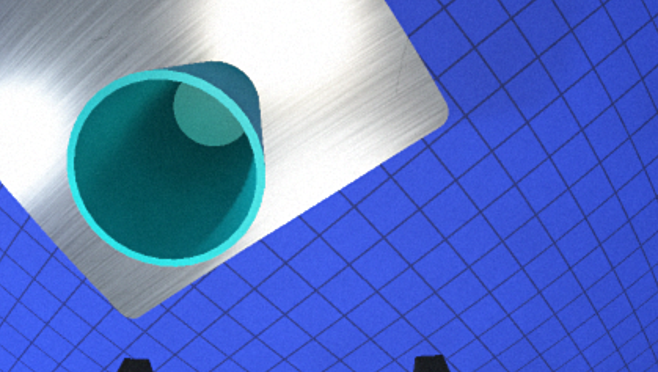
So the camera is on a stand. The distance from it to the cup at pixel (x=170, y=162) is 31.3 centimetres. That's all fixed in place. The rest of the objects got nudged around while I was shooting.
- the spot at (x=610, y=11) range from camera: 34 centimetres.
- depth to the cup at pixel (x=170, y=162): 31.3 centimetres.
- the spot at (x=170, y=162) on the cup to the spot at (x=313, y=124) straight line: 10.9 centimetres.
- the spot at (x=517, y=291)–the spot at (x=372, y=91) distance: 23.3 centimetres.
